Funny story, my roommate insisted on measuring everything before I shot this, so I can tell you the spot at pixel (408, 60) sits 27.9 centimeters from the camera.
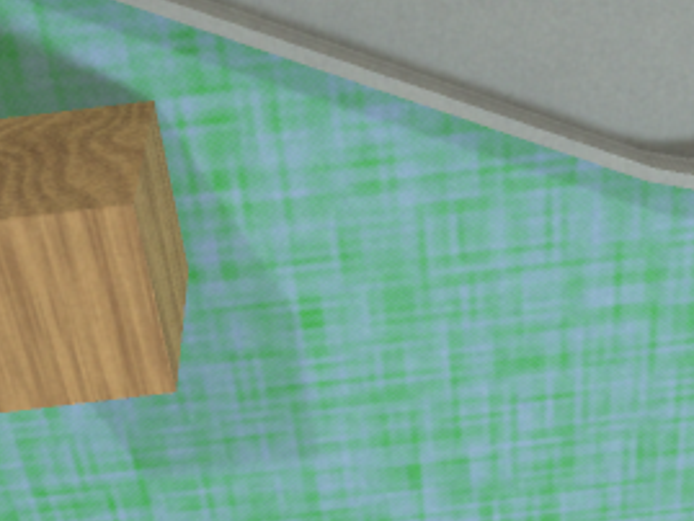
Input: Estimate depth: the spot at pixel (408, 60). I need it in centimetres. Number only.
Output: 27.9
